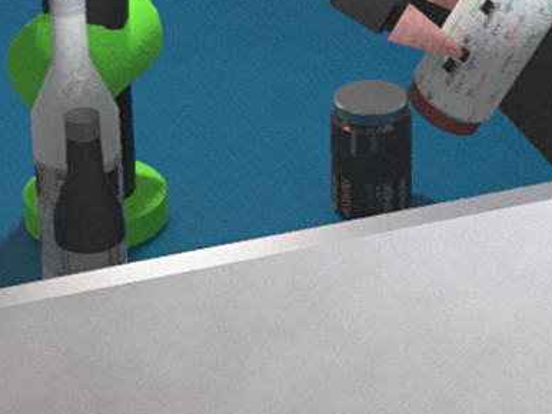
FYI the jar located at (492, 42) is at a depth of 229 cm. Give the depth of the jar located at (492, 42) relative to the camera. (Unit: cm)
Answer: 229 cm
